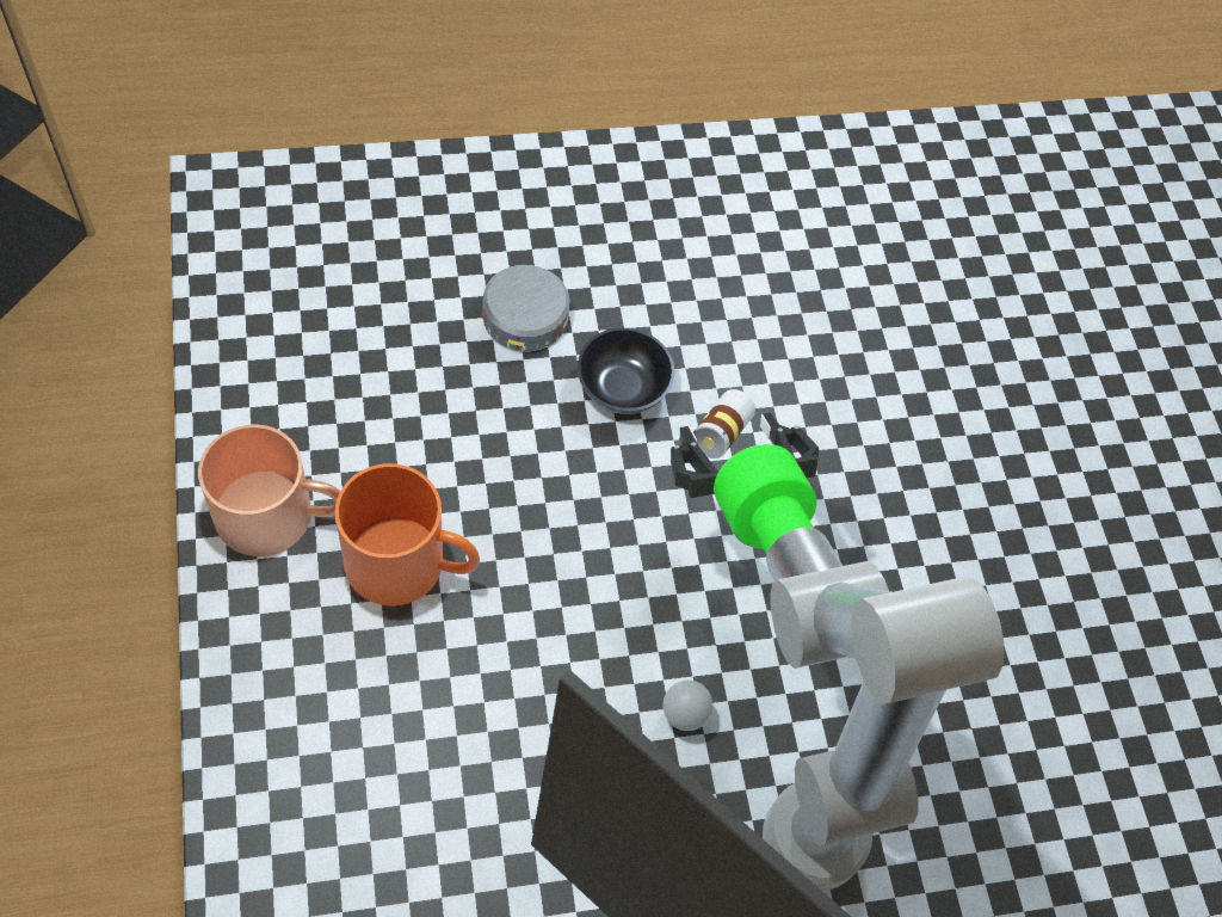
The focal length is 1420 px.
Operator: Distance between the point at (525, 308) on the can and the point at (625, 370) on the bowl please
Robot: 12 centimeters.
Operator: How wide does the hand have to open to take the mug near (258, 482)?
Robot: 11 centimeters.
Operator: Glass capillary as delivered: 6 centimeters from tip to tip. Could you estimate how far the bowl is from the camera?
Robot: 140 centimeters.
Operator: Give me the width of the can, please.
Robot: 8 centimeters.
